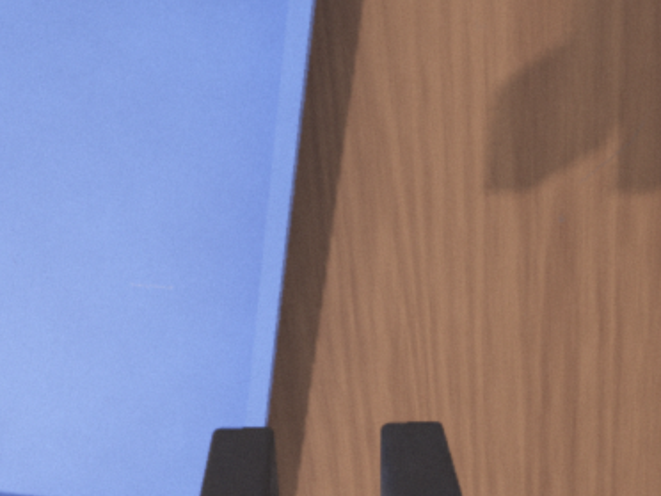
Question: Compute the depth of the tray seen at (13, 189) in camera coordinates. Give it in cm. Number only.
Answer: 17.3

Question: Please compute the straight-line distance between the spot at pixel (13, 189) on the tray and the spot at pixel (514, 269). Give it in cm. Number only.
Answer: 13.2

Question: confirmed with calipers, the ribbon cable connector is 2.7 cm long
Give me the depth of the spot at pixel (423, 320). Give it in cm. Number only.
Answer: 18.6

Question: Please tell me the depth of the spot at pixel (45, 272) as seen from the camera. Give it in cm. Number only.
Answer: 18

